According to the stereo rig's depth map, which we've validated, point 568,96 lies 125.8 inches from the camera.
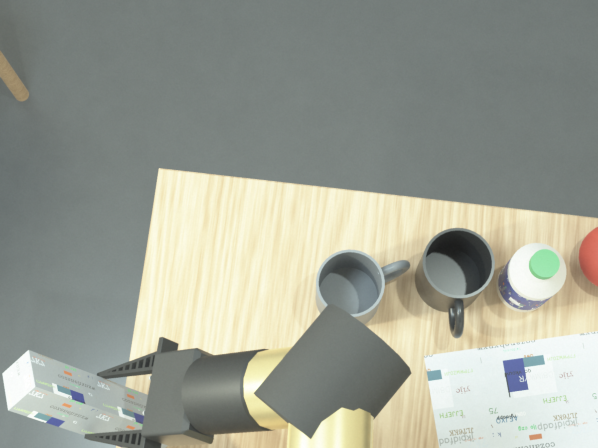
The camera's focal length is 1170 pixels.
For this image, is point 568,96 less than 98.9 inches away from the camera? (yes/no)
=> No.
